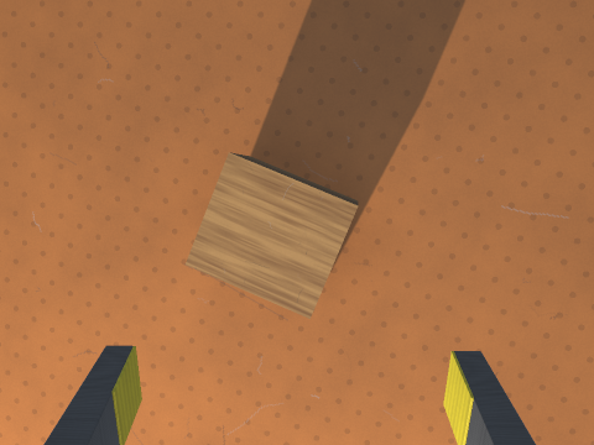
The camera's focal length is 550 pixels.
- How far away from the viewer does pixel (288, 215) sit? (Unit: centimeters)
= 22
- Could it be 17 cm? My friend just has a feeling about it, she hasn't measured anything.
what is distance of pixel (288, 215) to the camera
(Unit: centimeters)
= 22
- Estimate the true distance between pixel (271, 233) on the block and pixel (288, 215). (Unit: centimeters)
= 1
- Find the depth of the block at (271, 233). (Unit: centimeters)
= 23
